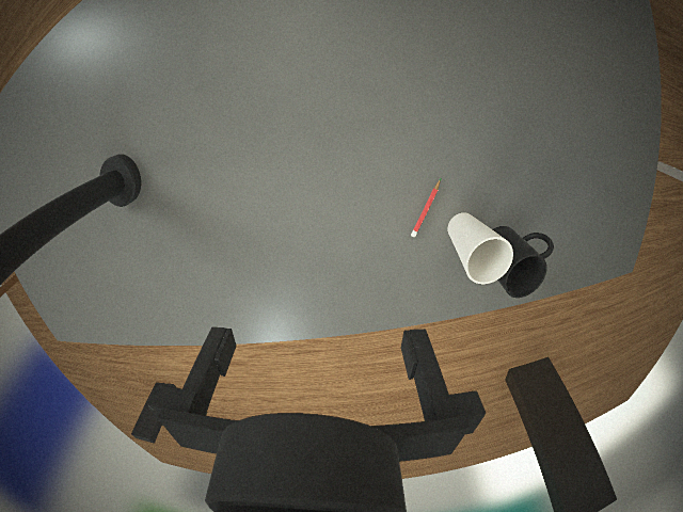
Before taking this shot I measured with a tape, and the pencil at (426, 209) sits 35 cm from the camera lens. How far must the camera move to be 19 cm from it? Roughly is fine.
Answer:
16 cm
